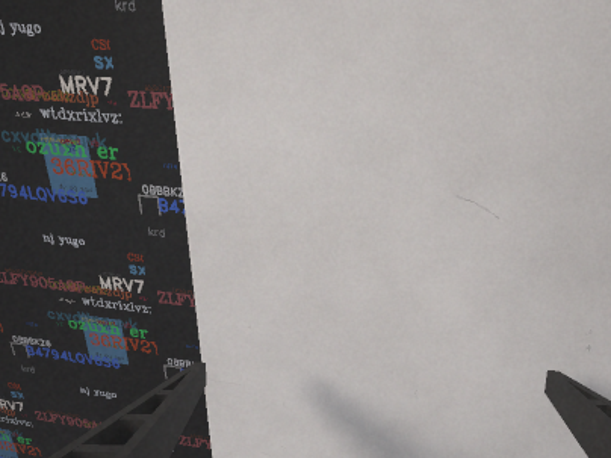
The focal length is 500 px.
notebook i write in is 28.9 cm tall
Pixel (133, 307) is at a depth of 102.7 cm.
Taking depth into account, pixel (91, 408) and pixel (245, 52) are 121.7 cm apart.
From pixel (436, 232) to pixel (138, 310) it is 96.7 cm.
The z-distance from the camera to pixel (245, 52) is 15.2 cm.
